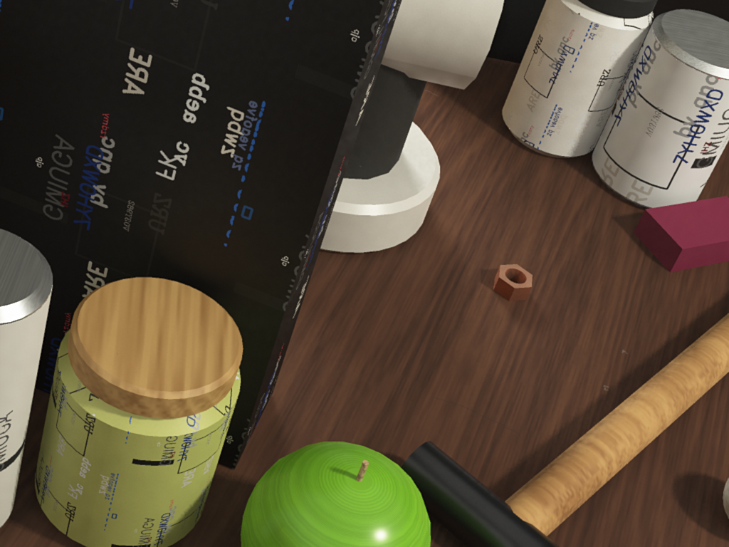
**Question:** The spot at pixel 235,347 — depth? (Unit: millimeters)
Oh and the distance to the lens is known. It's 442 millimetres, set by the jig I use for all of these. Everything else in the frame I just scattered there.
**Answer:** 442 millimetres

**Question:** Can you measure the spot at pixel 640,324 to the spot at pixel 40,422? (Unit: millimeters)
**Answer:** 274 millimetres

